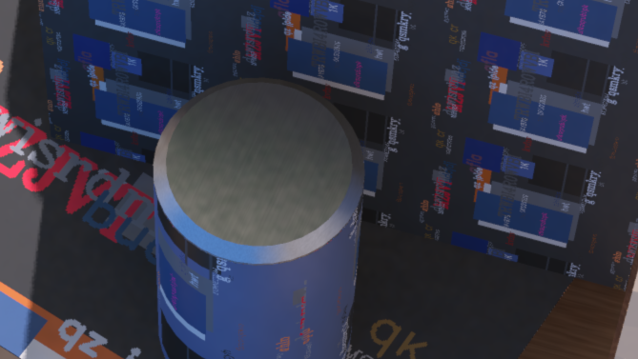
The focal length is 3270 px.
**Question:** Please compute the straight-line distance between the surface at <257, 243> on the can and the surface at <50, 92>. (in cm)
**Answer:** About 15.3 centimetres apart.

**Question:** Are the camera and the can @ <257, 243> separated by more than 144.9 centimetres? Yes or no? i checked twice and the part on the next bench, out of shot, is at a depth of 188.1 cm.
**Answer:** no

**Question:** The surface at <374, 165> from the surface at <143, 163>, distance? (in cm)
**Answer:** About 9.3 centimetres apart.

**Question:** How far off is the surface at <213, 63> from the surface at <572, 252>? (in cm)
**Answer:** They're about 14.4 centimetres apart.

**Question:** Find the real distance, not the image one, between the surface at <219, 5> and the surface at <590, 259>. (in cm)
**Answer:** Around 16.9 centimetres, point to point.

